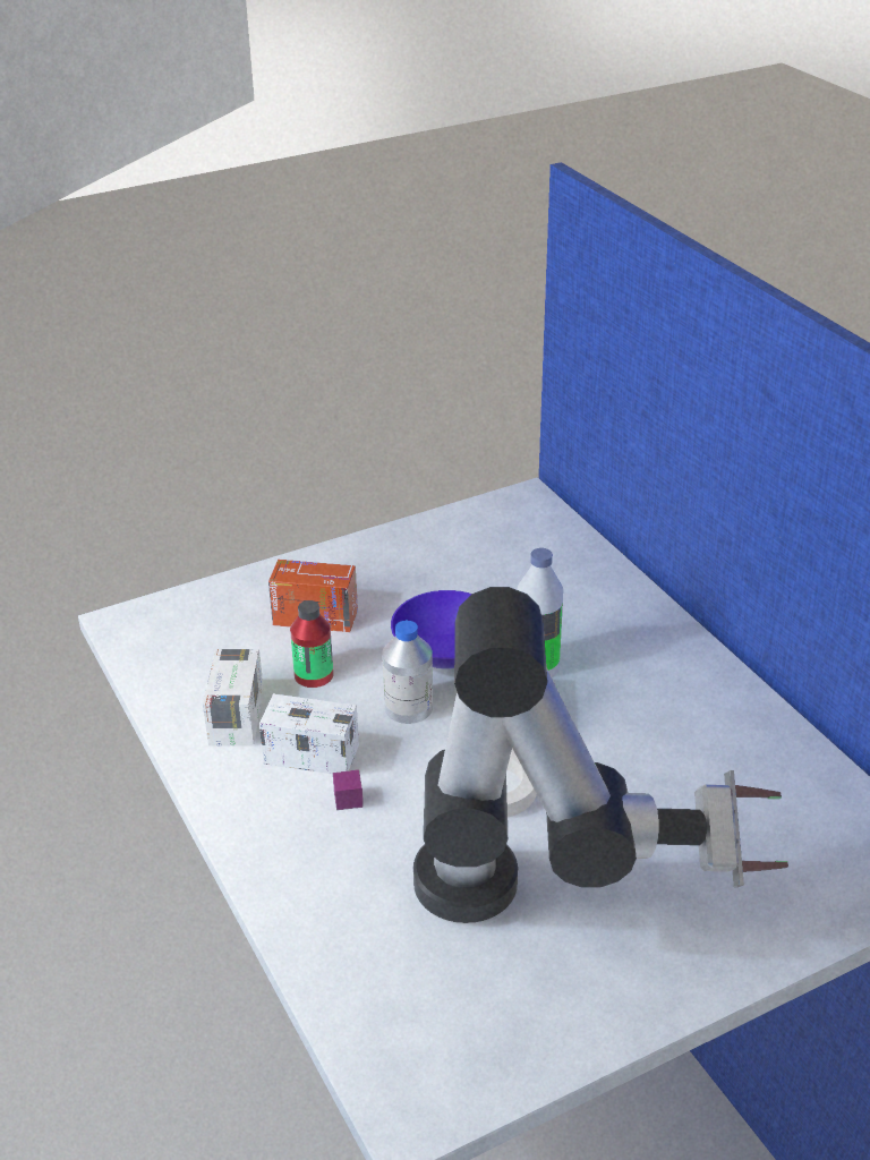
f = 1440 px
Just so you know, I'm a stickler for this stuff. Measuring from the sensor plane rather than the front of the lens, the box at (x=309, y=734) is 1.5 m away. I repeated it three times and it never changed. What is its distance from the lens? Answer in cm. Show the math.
Depth = 150.0 cm (given)
Answer: 150.0 cm
